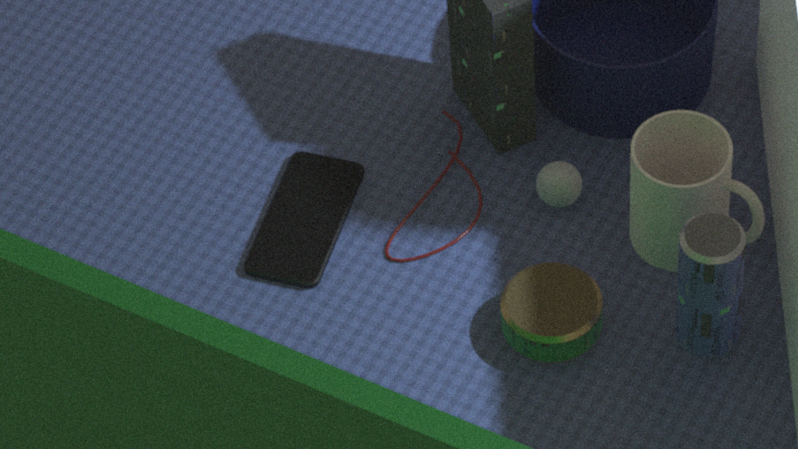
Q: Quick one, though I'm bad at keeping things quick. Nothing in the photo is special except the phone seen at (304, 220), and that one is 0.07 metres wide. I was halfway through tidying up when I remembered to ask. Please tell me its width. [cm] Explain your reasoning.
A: Actual size: about 7.0 cm (from the question)
No estimate is needed, so the answer is 7.0 cm.
